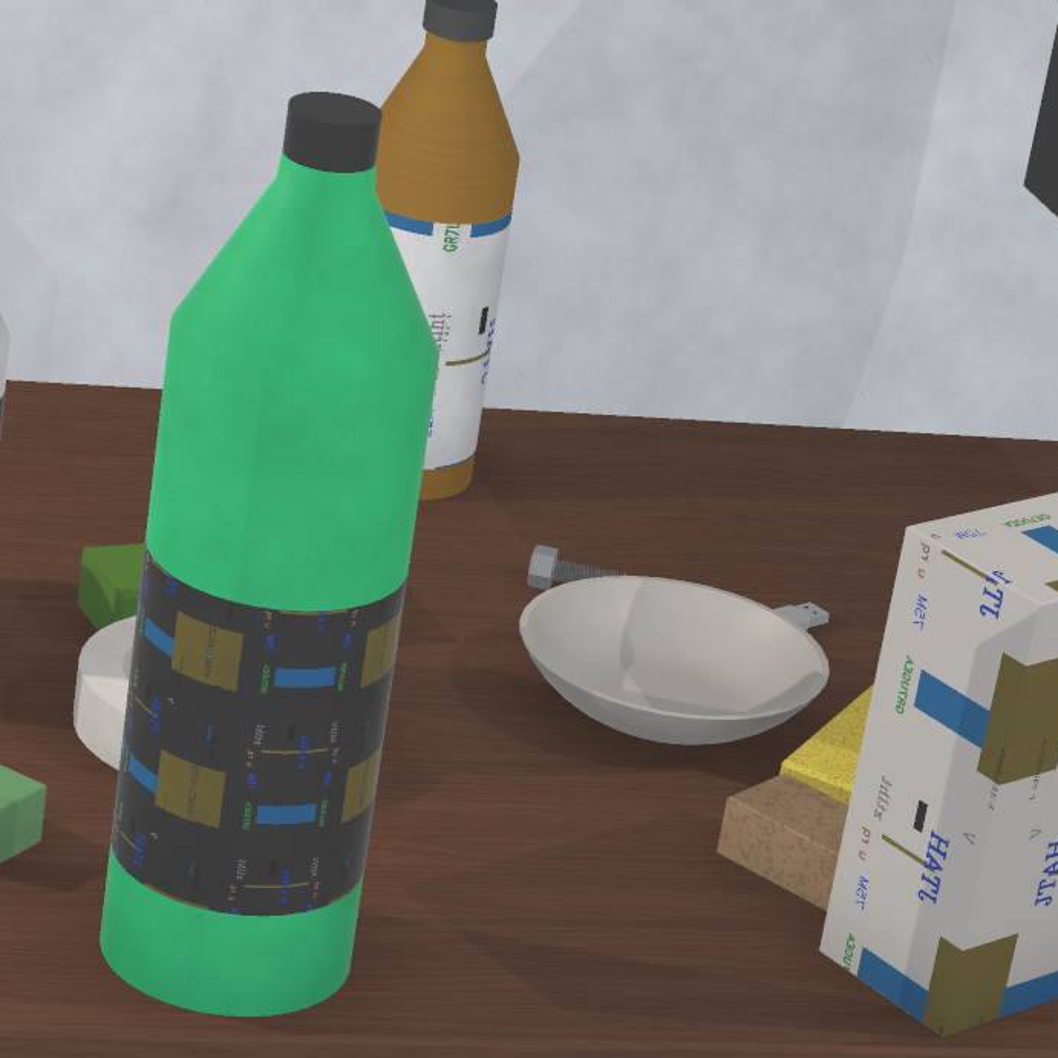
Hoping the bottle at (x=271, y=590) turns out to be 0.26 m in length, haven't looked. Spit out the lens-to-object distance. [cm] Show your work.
Actual size ~ 31.7 cm
Edges: (208, 1013), (340, 93)
Size in pixels = sqrt((340 - 208)**2 + (1013 - 93)**2) = 929 px
Focal length ~ 4250 px
Distance = focal length * actual size / size in pixels = 4250 * 31.7 / 929 = 145.0 cm
